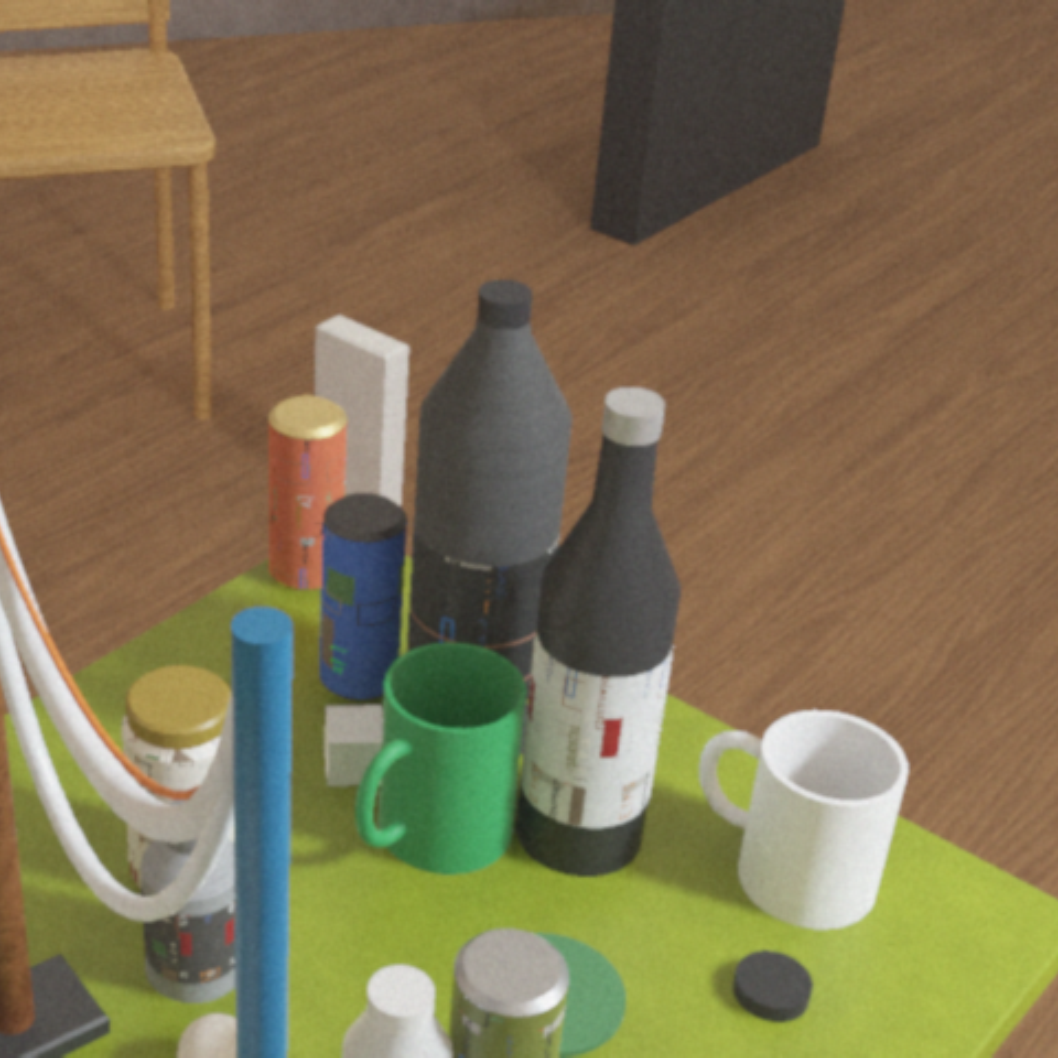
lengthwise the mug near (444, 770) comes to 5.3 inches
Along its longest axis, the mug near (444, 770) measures 5.3 inches.
